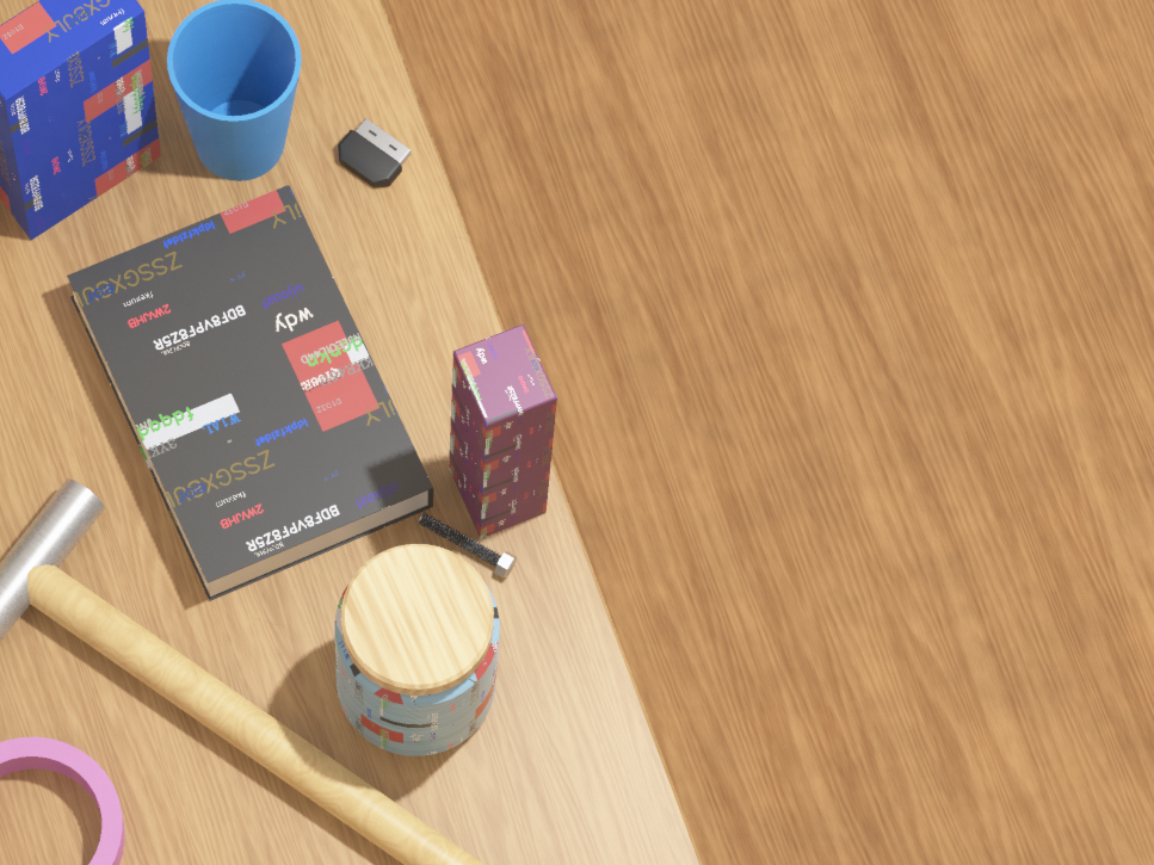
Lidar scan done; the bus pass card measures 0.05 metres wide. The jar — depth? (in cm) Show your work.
Physical size ≈ 8.4 cm
Edge pixels: (335, 650), (498, 650)
Size in the image = 498 - 335 = 163 px
Focal length ≈ 4760 px
Distance = focal length · physical size / size in the image = 4760 · 8.4 / 163 = 245.3 cm
